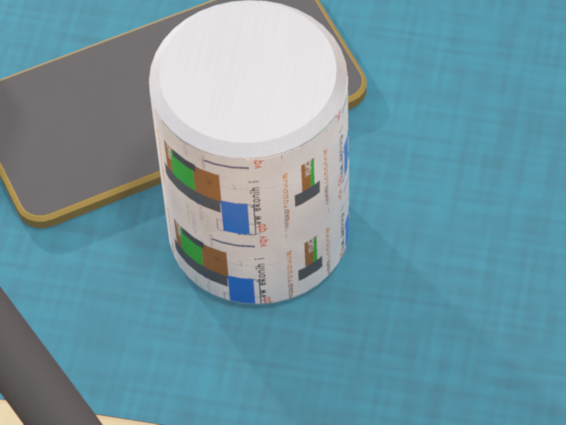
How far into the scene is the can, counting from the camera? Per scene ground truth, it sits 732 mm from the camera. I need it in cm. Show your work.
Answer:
Distance from the camera: about 73.2 cm (given)
So the depth is 73.2 cm.
